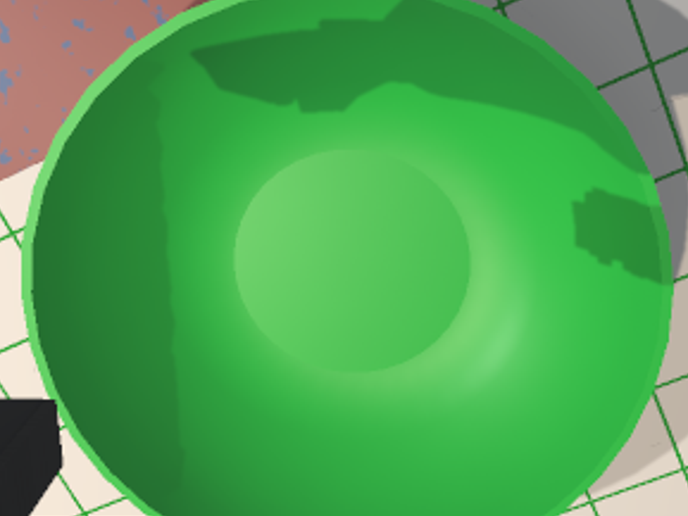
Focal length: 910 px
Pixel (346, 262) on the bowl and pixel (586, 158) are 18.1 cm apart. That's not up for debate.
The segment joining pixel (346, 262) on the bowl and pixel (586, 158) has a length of 18.1 cm.
